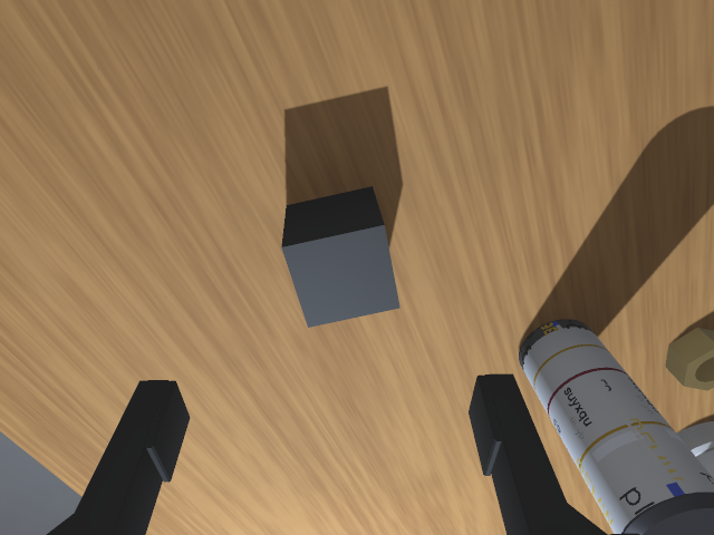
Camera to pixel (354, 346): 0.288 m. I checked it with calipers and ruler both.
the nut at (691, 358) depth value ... 0.296 m
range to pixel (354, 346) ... 0.288 m
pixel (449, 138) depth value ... 0.225 m
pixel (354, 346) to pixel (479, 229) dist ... 0.104 m
